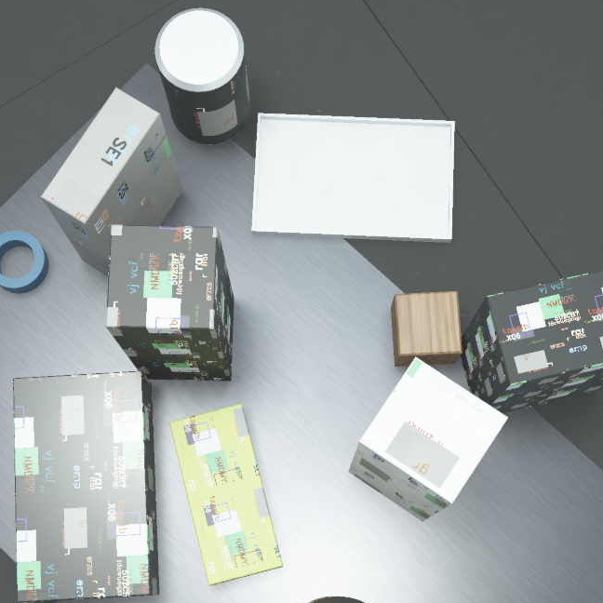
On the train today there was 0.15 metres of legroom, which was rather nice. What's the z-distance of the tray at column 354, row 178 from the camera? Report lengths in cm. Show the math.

Real size ≈ 10.2 cm
Edge pixels: (351, 237), (356, 117)
Apparent size = √((356 - 351)² + (237 - 117)²) = 120 px
Focal length ≈ 1280 px
Distance = focal length × real size / apparent size = 1280 × 10.2 / 120 = 108.8 cm
